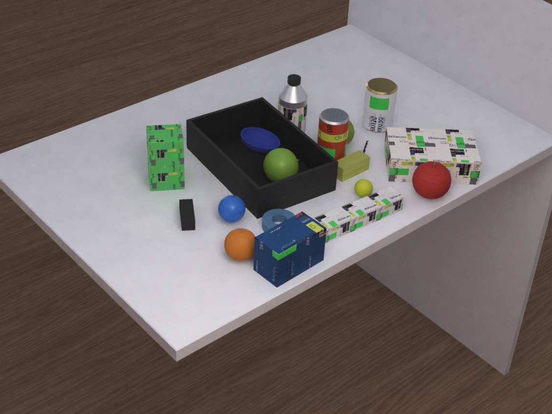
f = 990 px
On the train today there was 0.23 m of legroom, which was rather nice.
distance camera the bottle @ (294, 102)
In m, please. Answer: 2.21 m
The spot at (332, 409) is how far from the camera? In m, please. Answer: 2.68 m
